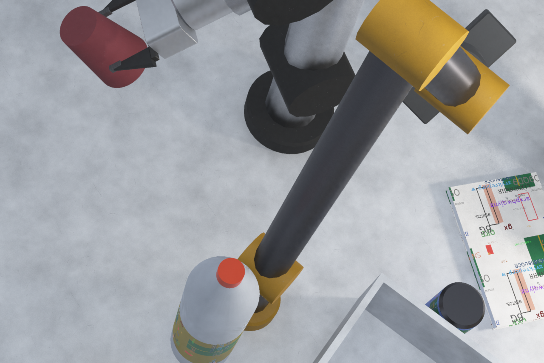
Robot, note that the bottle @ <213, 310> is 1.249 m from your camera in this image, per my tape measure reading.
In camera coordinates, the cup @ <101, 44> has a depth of 1.223 m.
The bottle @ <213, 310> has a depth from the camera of 1.249 m.
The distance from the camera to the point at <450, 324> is 1.48 m.
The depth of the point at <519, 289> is 1.672 m.
